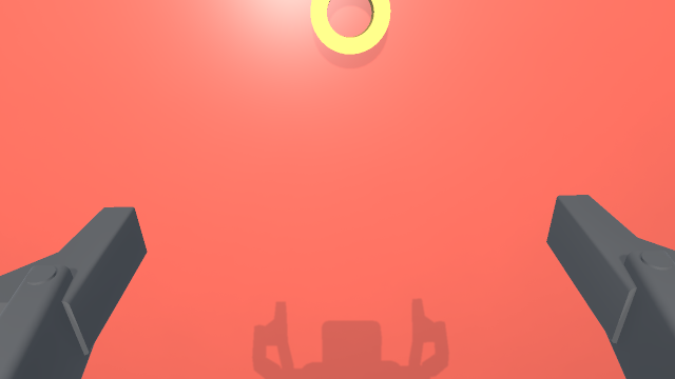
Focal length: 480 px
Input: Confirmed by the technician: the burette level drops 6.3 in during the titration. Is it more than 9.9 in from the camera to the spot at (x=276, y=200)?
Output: Yes
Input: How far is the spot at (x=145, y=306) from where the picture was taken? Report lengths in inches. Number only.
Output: 16.3
